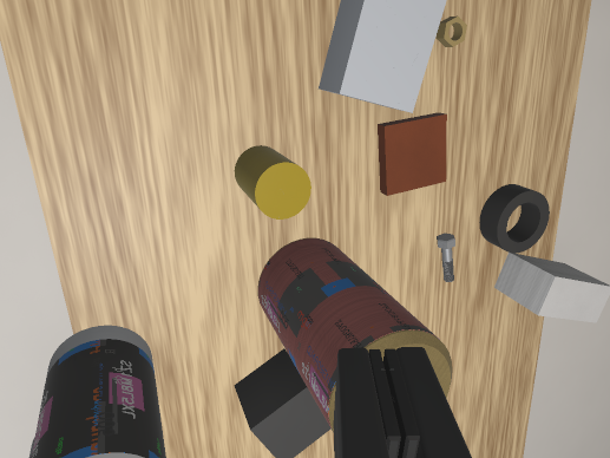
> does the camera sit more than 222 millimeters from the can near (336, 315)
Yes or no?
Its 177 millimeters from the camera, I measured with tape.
no
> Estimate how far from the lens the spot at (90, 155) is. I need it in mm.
about 188 millimeters
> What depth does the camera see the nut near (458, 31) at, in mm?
about 226 millimeters
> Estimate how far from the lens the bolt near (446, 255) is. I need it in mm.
about 269 millimeters
